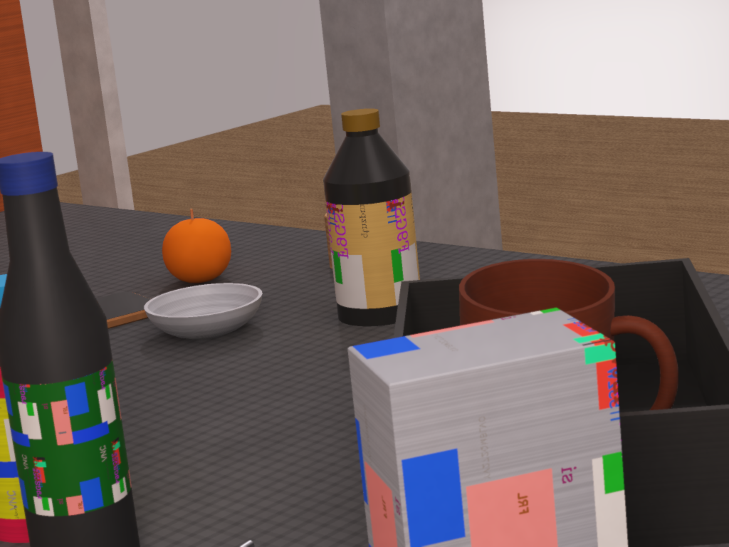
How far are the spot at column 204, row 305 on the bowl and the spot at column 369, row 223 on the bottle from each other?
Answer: About 17.8 cm.
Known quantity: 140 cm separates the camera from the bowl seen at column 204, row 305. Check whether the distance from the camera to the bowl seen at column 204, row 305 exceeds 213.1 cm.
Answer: Nope.
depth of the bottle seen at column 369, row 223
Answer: About 130.7 cm.
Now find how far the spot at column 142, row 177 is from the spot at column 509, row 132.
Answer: About 147.8 cm.
